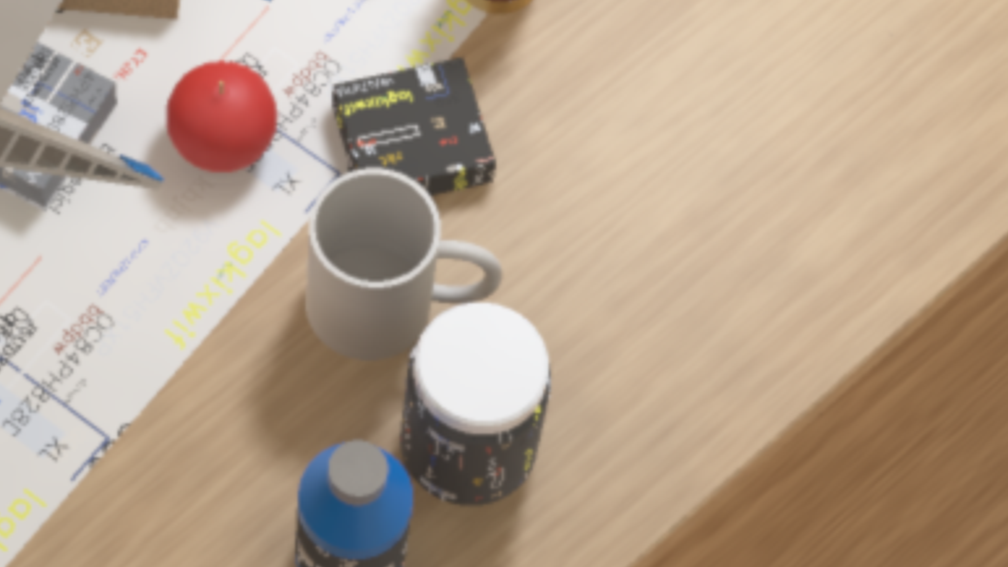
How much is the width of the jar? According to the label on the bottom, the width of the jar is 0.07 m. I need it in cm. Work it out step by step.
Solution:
Actual size ≈ 7.0 cm, as given
So the width is 7.0 cm.
